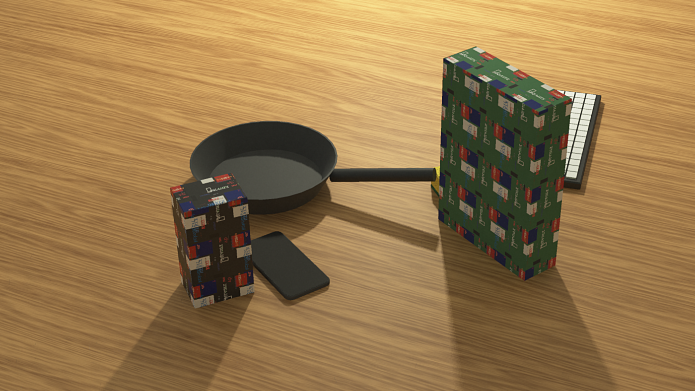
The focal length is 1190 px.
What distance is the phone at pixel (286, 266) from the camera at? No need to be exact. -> 6 feet
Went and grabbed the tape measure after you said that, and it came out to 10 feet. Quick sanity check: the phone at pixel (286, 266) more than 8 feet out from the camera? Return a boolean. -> true
